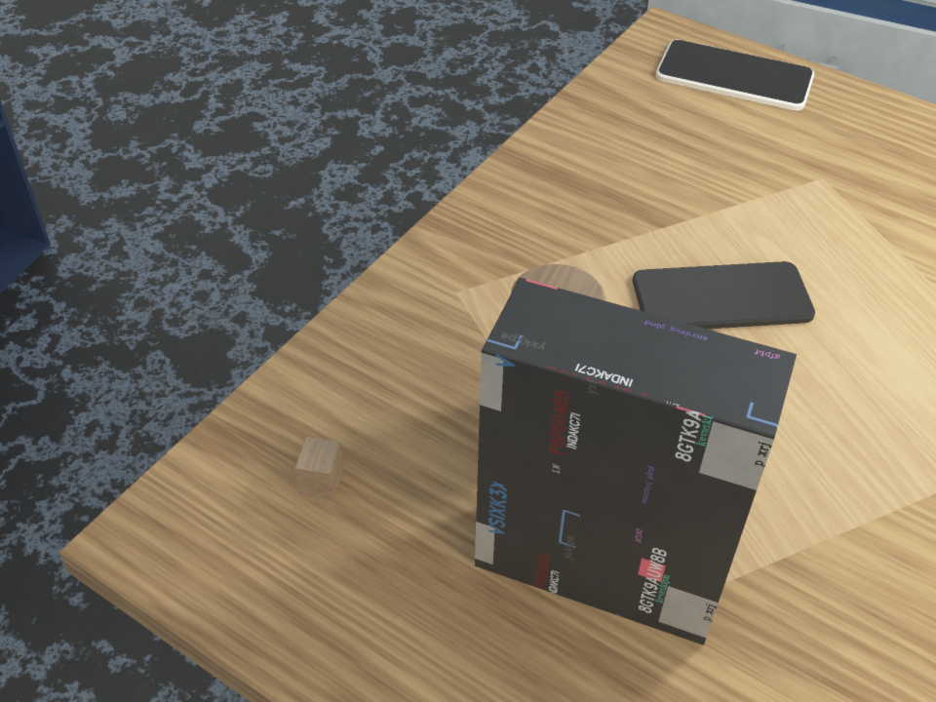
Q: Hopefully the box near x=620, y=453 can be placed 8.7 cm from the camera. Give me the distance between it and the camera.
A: Maybe 62.2 cm.
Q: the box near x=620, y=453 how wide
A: Just about 15.7 cm.
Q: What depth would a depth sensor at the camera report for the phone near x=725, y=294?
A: I'd estimate 93.2 cm.
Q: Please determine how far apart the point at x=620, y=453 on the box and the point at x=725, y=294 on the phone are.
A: The distance is about 35.1 cm.
